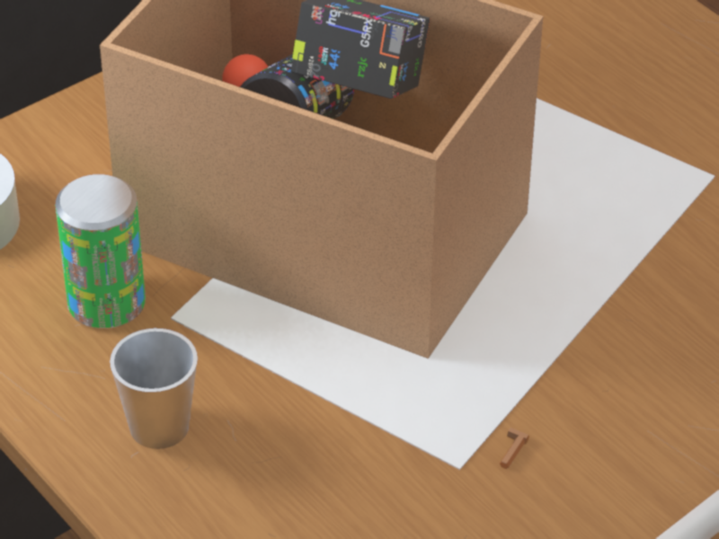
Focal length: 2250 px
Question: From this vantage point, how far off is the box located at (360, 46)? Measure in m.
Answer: It's 1.82 m away.

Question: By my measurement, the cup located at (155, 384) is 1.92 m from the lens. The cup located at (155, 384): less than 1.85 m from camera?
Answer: no

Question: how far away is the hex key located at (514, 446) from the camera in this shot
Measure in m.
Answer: The camera is 1.9 m from the hex key located at (514, 446).

